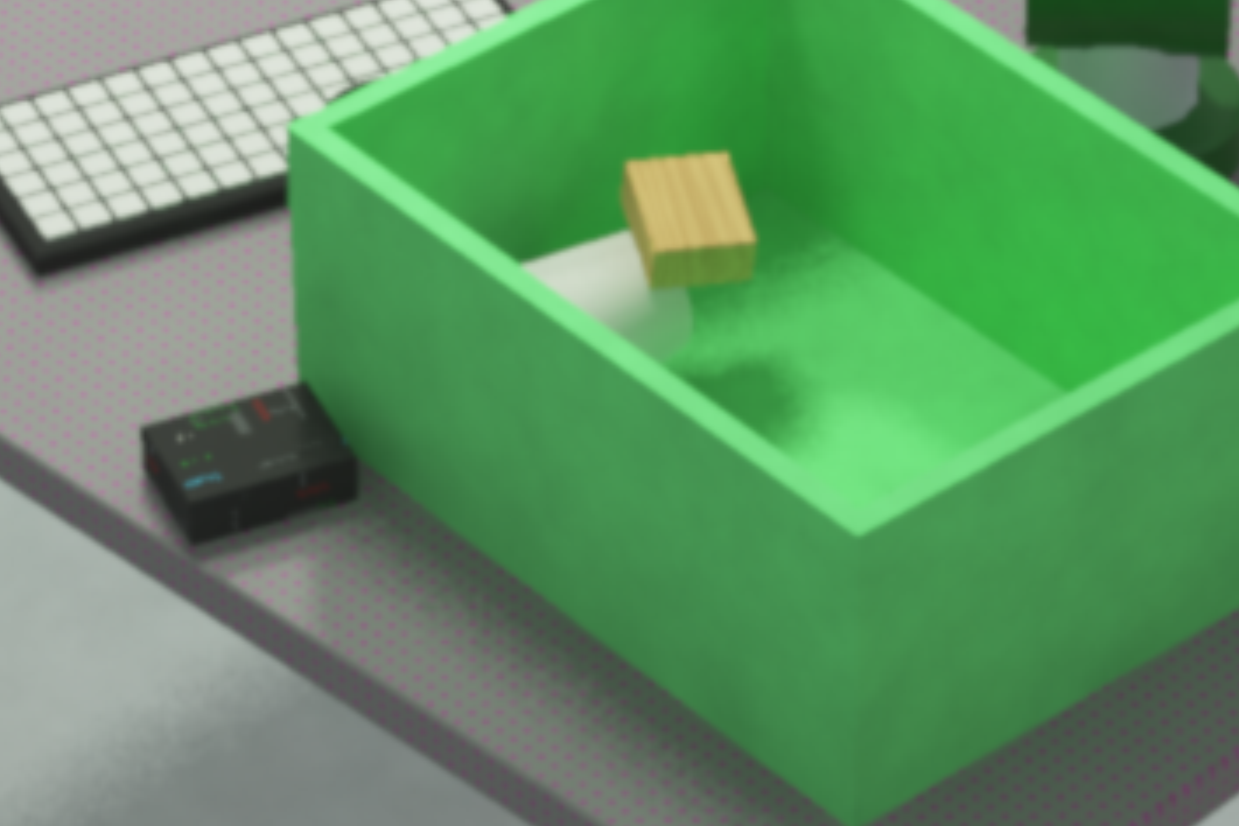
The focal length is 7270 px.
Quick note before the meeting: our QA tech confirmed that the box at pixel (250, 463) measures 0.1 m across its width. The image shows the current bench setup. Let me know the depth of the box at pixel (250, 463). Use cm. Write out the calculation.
Real span = 10.0 cm (as stated)
Opposite edges: (154, 489), (342, 436)
Span in the image = √((342 - 154)² + (489 - 436)²) = 195 px
Depth = focal length × real span / span in the image = 7270 × 10.0 / 195 = 372.8 cm
